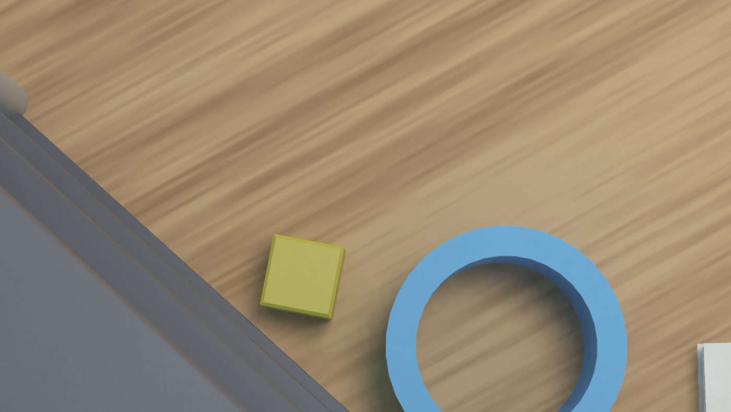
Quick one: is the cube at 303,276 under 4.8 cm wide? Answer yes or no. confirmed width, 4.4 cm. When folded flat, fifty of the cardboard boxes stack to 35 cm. yes
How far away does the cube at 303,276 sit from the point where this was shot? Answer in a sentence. Seen from the camera, the cube at 303,276 lies at a depth of 105.4 cm.
